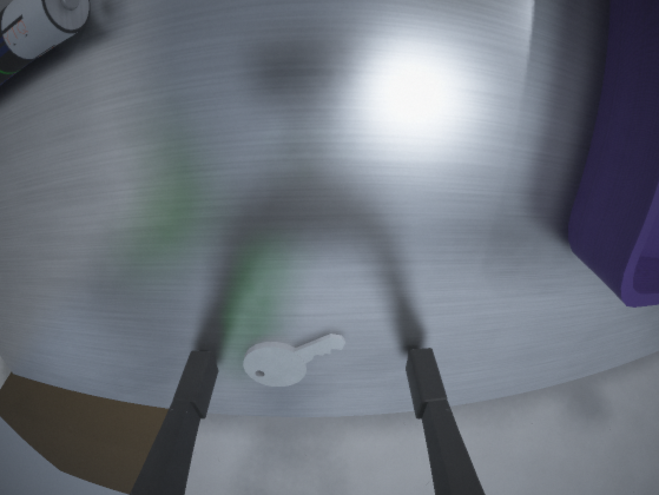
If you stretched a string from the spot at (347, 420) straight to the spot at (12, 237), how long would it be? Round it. Approx. 45 centimetres
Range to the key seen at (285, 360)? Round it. Approx. 12 centimetres
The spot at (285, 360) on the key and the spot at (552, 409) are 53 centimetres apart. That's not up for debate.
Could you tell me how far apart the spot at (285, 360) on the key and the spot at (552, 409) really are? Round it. 53 centimetres
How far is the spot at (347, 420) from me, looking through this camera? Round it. Approx. 42 centimetres
